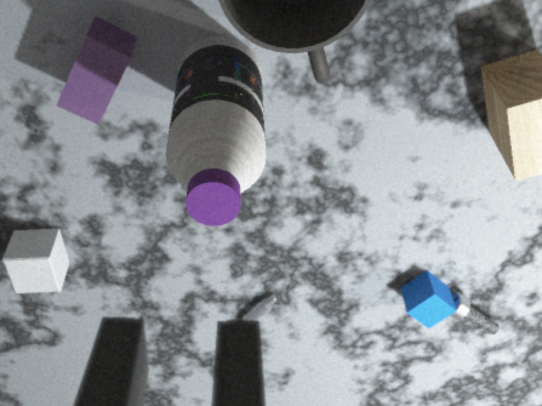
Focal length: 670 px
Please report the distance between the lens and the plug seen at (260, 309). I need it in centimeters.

62.1 cm

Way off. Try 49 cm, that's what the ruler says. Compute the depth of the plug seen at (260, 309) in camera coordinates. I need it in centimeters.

49 cm

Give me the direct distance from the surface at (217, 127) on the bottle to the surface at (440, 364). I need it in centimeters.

33.6 cm

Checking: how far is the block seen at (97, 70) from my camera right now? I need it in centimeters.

35.3 cm

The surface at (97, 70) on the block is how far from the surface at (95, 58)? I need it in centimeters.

0.7 cm

